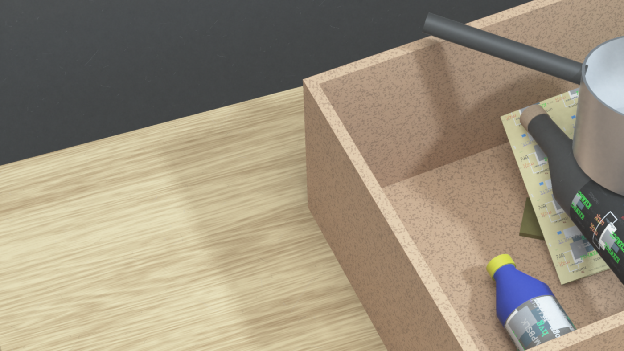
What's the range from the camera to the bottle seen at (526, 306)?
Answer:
Somewhere near 1.6 m.
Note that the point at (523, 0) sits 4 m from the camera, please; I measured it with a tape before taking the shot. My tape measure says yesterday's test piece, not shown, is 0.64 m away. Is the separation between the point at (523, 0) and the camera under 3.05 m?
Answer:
Nope.
